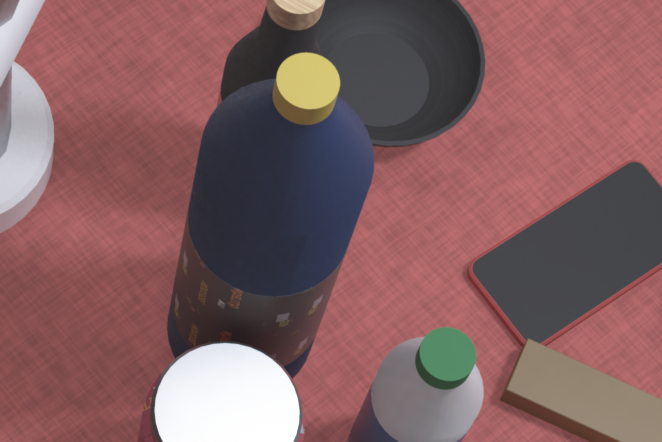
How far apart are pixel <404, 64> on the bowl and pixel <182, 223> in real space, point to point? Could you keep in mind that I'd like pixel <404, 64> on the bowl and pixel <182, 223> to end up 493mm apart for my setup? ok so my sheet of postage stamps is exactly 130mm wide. 183mm
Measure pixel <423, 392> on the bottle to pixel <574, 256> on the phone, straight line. 233mm
